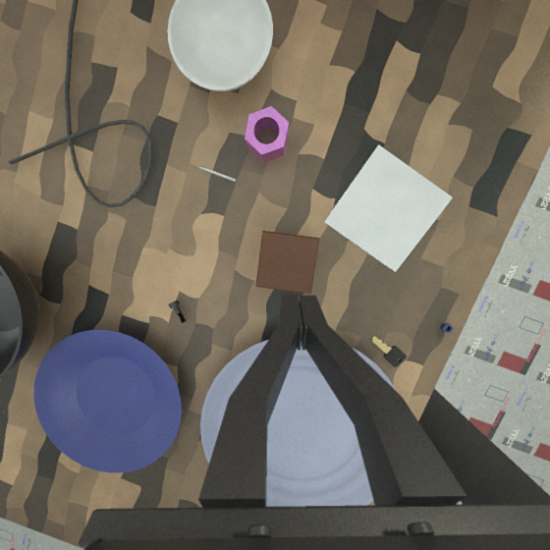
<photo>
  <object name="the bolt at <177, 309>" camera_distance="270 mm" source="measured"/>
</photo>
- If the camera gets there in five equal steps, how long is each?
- 54 mm
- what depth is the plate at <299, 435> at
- approx. 284 mm
